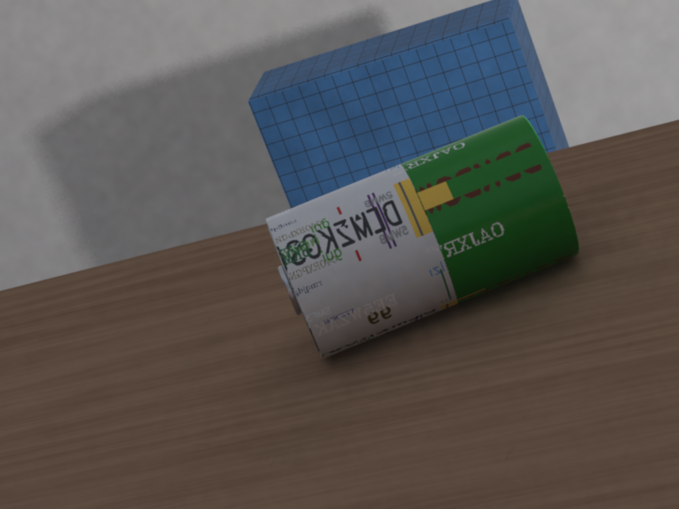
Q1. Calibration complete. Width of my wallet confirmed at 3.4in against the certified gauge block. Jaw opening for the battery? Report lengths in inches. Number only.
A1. 1.3

